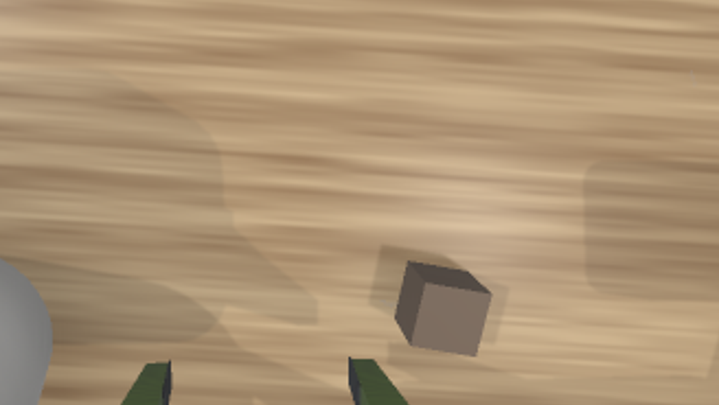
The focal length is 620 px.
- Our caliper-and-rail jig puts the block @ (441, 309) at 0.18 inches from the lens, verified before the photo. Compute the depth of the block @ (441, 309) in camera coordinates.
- About 7.1 inches, going by the photo. Is 0.18 inches a typo?
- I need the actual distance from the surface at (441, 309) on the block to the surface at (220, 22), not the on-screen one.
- 4 inches
